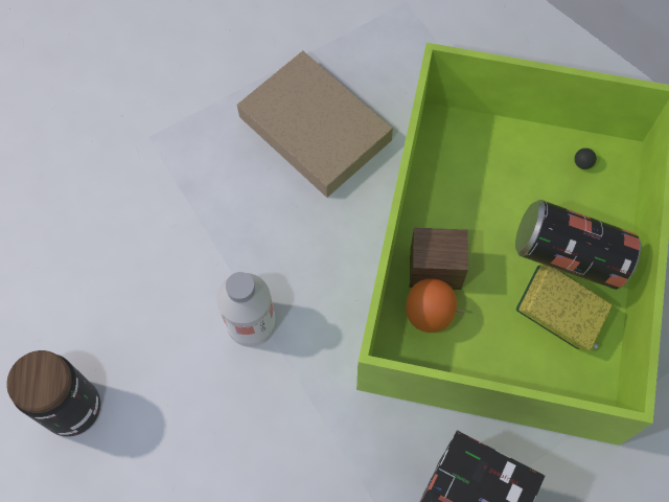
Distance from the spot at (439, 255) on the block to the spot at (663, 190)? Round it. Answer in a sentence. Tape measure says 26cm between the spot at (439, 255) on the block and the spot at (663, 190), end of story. The Euclidean distance from the spot at (439, 255) on the block to the spot at (663, 190) measures 26cm.
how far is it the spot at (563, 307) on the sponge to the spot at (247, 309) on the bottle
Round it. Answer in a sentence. The Euclidean distance from the spot at (563, 307) on the sponge to the spot at (247, 309) on the bottle measures 36cm.
